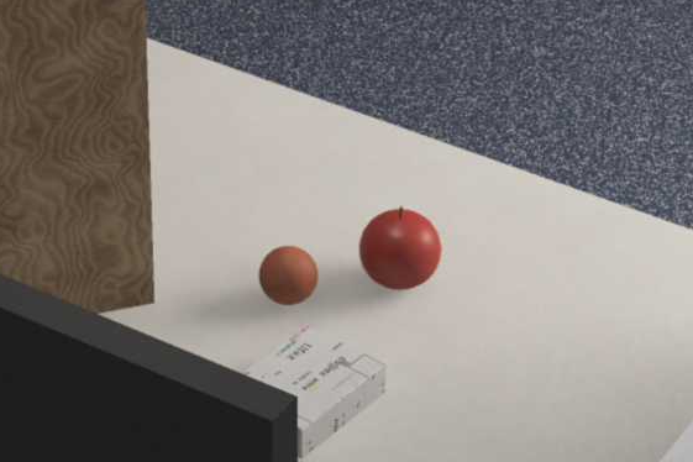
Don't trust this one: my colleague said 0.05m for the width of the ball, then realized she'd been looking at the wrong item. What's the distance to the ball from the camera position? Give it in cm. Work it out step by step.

True size ≈ 4.1 cm
Opposite edges: (260, 275), (316, 275)
Apparent size = 316 - 260 = 56 px
Focal length ≈ 2860 px
Depth = focal length * true size / apparent size = 2860 * 4.1 / 56 = 209.4 cm
